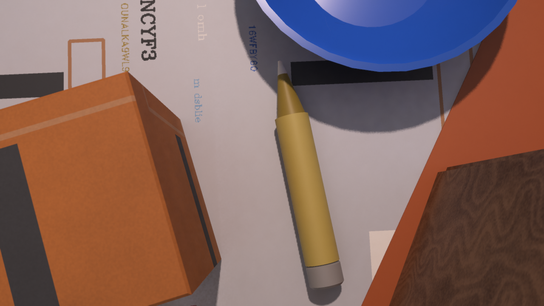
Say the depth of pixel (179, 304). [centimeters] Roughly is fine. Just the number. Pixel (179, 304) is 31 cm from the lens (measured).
31

